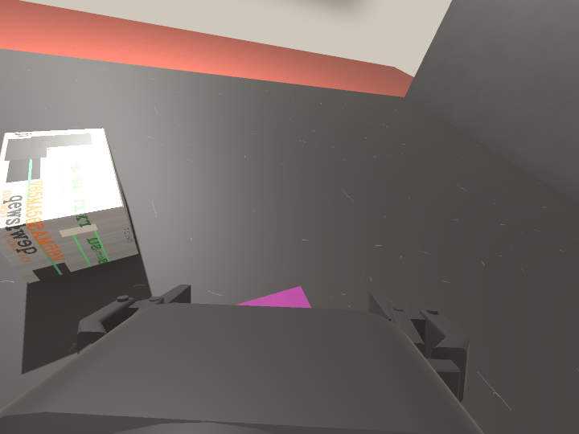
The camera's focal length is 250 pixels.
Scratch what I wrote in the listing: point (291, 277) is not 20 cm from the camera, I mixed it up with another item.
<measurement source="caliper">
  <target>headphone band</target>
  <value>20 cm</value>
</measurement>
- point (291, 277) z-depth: 22 cm
